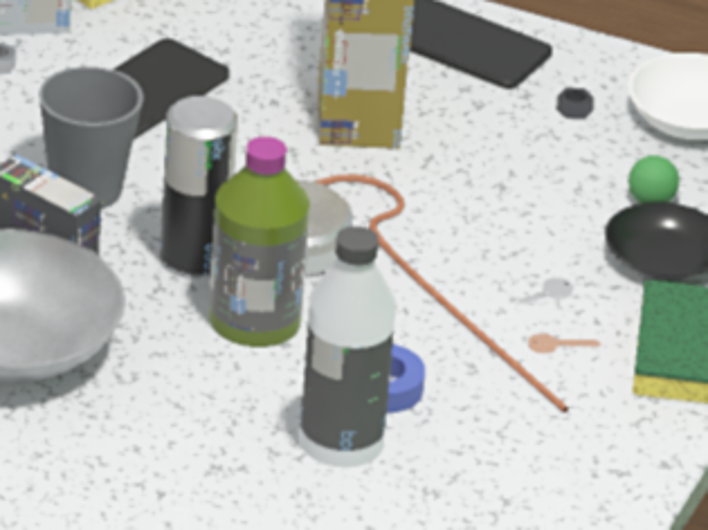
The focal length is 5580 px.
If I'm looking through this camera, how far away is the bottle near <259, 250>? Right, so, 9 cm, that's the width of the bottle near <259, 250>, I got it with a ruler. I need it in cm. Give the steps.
Real span = 9.0 cm (as stated)
Edge pixels: (215, 238), (307, 244)
Span in the image = √((307 − 215)² + (244 − 238)²) = 92 px
Depth = focal length × real span / span in the image = 5580 × 9.0 / 92 = 545.9 cm
